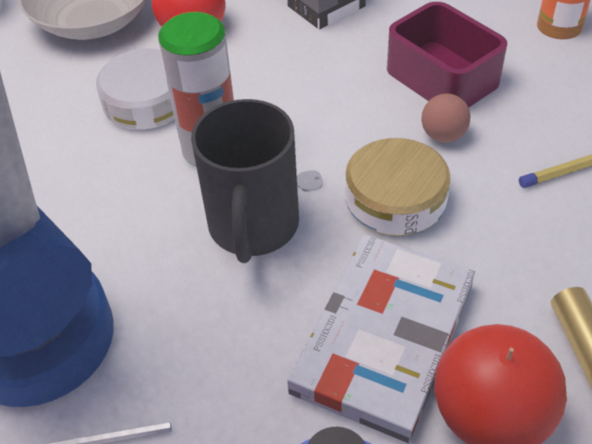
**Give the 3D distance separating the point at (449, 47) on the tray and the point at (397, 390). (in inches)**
15.4 in

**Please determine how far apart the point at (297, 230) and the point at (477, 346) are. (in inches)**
8.1 in

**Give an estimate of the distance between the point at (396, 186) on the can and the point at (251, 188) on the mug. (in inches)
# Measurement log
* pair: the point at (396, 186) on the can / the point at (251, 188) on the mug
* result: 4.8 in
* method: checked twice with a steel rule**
4.8 in

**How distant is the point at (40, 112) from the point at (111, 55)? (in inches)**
3.8 in

